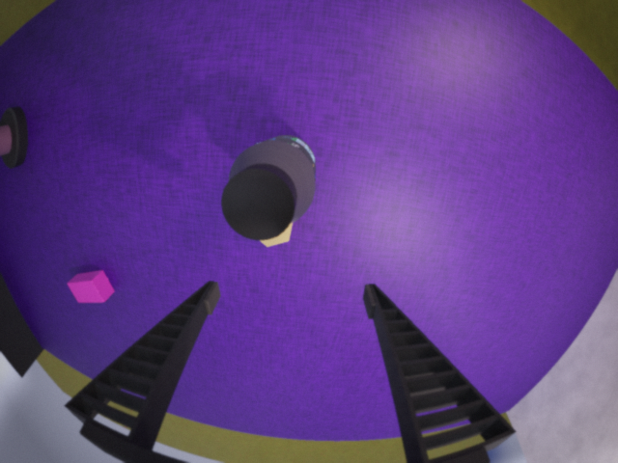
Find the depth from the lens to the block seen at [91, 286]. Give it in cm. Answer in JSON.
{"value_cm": 22.5}
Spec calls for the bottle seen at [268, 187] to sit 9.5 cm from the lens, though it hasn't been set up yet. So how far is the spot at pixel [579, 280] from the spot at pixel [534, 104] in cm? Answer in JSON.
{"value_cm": 32.4}
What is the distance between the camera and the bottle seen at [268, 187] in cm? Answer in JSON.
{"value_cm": 9.3}
